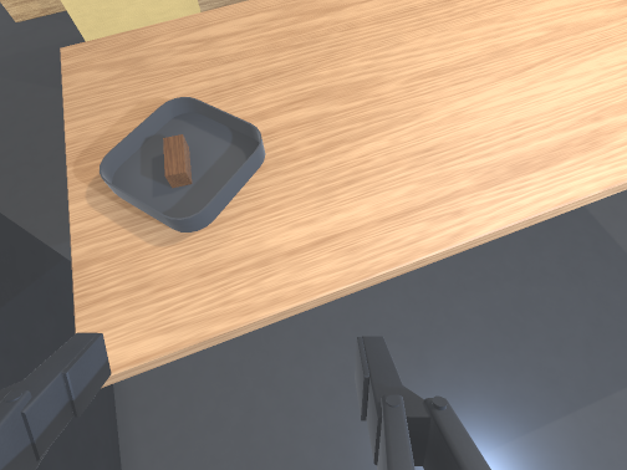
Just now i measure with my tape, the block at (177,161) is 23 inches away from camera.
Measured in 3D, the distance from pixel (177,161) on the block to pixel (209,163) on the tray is 2.1 inches.
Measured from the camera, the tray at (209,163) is 24.4 inches away.
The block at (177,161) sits 23 inches from the camera.
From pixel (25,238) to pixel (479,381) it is 64.5 inches.
